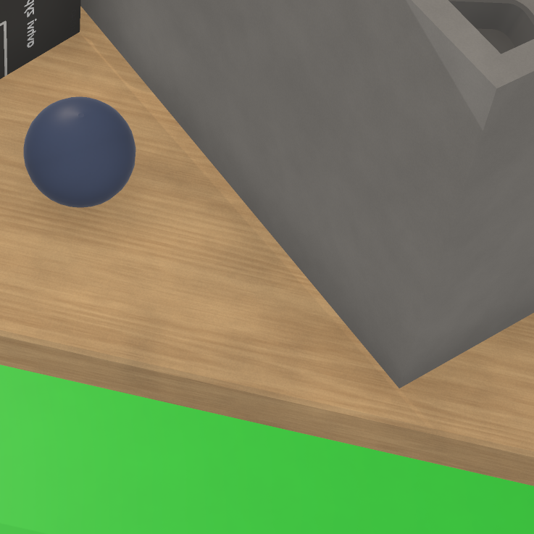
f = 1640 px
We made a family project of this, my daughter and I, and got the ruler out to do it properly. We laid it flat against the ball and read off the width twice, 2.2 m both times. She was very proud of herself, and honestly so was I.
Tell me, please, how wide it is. That 2.2 m doesn't fit this picture. I'd estimate 2.2 in.
